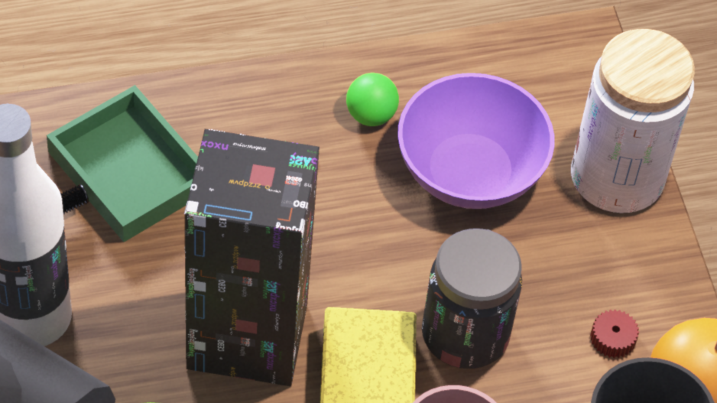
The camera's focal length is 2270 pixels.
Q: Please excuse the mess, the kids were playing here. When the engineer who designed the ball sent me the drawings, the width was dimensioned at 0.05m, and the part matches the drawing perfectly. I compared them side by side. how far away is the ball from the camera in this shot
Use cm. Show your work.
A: True size ~ 5.0 cm, as given
Edges: (346, 99), (398, 99)
Apparent size = 398 - 346 = 52 px
Depth = focal length * true size / apparent size = 2270 * 5.0 / 52 = 218.3 cm
